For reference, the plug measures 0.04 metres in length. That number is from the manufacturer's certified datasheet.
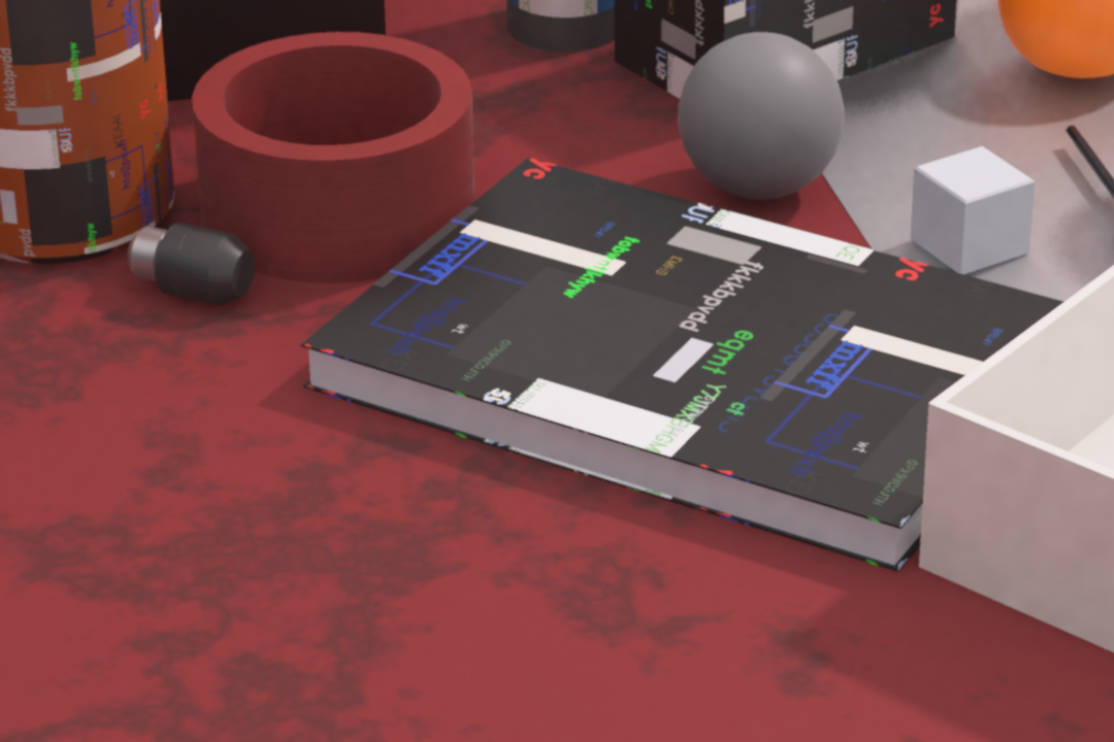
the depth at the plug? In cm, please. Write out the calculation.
Physical size ≈ 4.0 cm (given)
Edge pixels: (129, 249), (253, 275)
Apparent size = √((253 - 129)² + (275 - 249)²) = 127 px
Focal length ≈ 3330 px
Depth = focal length × physical size / apparent size = 3330 × 4.0 / 127 = 104.9 cm
